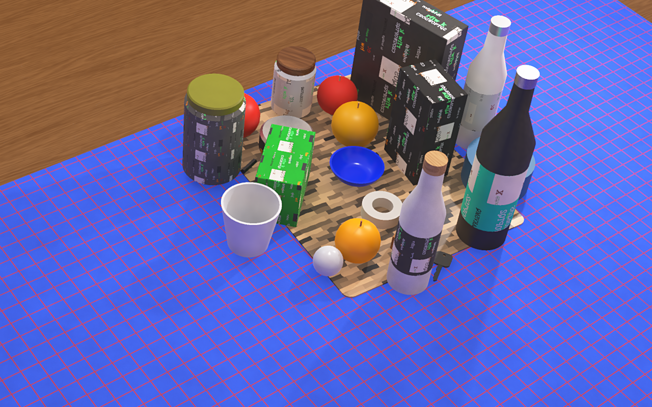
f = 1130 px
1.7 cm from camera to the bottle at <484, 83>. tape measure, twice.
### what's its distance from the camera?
It looks closer to 1.73 metres, so I'd double-check that 1.7 cm.

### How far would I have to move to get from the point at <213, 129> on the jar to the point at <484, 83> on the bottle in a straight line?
0.43 metres.

